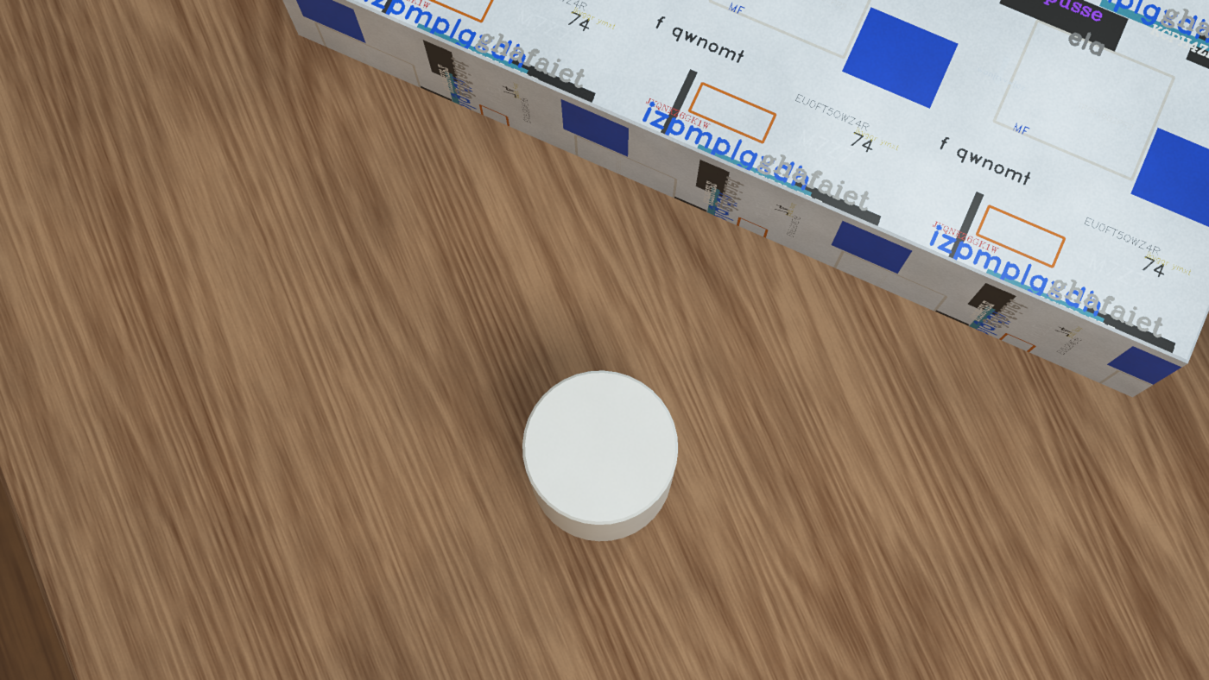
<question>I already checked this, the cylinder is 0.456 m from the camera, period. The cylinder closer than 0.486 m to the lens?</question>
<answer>Yes.</answer>
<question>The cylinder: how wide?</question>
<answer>0.039 m</answer>
